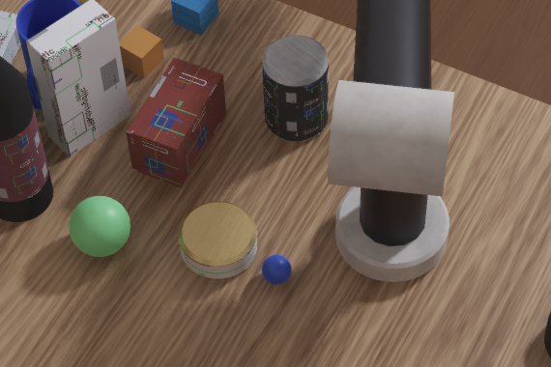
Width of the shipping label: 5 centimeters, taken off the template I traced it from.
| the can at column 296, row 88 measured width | 7 centimeters |
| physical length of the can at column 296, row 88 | 13 centimeters |
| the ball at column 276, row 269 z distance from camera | 169 centimeters |
